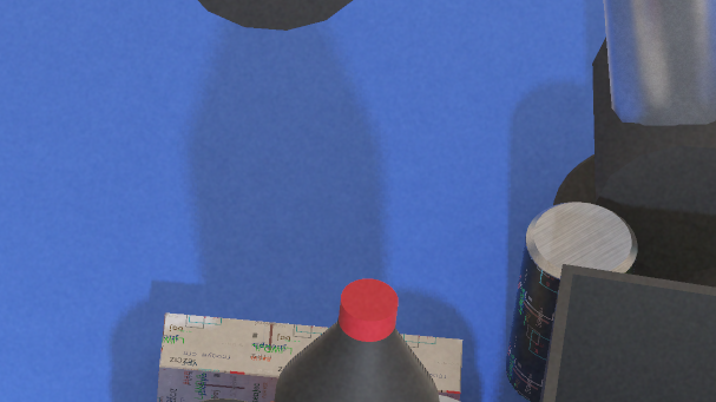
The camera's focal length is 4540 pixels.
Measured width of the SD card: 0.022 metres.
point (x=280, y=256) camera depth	2.8 metres
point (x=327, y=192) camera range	2.84 metres
